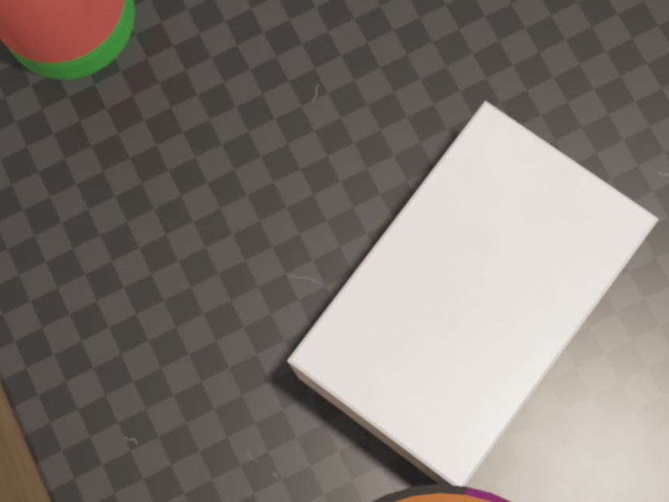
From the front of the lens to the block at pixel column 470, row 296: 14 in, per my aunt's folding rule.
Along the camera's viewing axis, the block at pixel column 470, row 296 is 14 in out.
